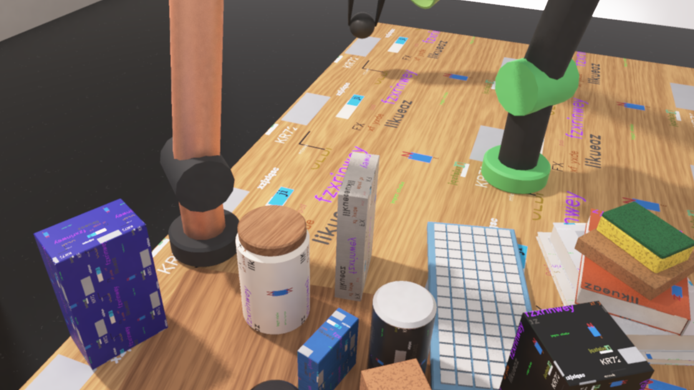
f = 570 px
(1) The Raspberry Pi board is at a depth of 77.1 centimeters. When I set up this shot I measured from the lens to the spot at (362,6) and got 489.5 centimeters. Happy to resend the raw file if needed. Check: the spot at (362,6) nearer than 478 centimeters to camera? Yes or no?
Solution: no
